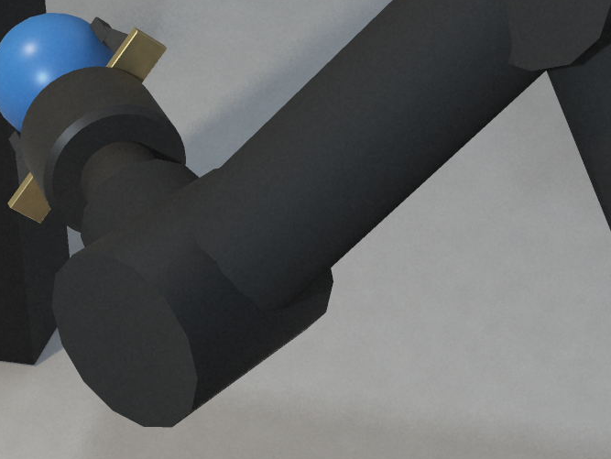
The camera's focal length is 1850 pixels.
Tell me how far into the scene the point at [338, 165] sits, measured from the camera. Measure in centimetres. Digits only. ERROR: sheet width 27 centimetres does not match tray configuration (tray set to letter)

77.5

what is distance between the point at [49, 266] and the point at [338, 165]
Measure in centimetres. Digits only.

173.4

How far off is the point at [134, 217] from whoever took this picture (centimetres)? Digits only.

83

